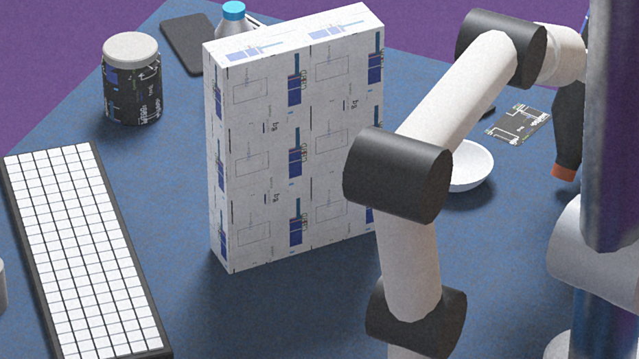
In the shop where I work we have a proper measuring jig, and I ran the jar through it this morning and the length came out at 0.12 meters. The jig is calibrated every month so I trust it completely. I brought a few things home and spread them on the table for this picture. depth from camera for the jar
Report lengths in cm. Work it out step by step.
Actual span = 12.0 cm (your figure)
Endpoints: (128, 32), (135, 125)
Span in the image = sqrt((135 - 128)**2 + (125 - 32)**2) = 93 px
Focal length ~ 2000 px
Distance = focal length * actual span / span in the image = 2000 * 12.0 / 93 = 258.1 cm
